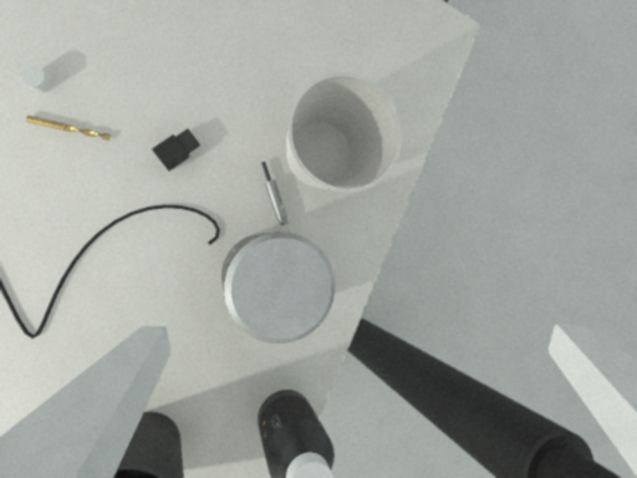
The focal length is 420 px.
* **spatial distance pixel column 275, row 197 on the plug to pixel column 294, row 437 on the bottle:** 0.194 m.
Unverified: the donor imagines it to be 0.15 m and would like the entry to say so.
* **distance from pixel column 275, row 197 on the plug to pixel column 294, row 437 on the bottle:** 0.194 m.
